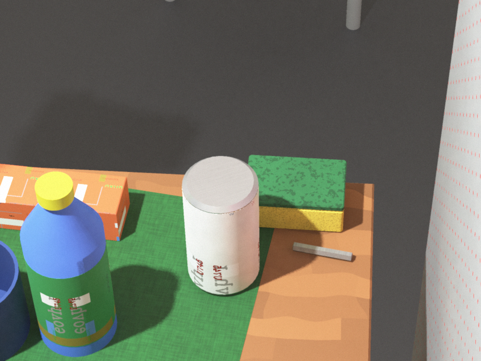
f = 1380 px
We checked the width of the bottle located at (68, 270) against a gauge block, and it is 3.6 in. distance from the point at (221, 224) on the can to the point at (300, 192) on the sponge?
7.1 in
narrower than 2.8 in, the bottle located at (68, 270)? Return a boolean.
False
